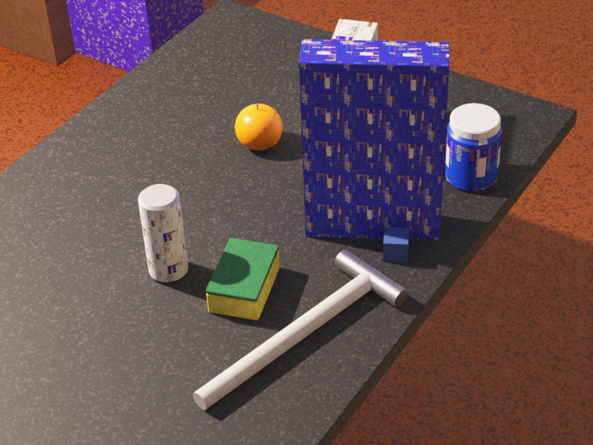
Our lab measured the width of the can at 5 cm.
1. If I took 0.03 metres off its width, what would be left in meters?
0.02
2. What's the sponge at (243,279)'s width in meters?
0.07
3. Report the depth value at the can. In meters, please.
1.56
